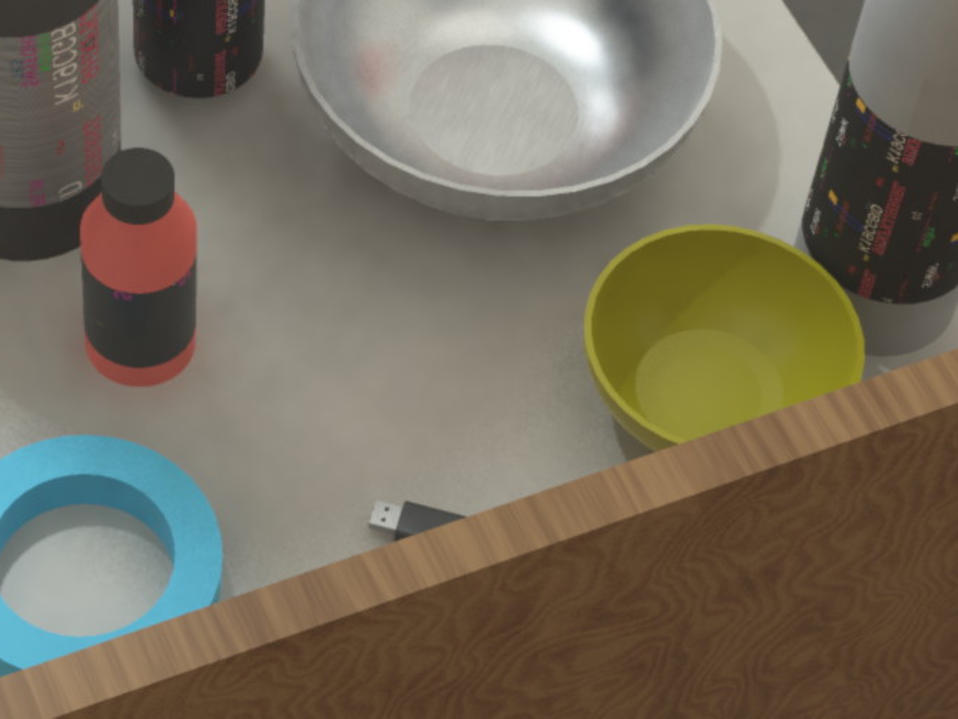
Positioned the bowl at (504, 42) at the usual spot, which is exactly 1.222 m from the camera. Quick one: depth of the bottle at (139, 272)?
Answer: 1.057 m.
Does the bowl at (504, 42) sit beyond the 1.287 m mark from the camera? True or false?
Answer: False.
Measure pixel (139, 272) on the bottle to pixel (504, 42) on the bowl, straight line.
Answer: 0.241 m.
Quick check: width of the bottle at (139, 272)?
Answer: 0.043 m.
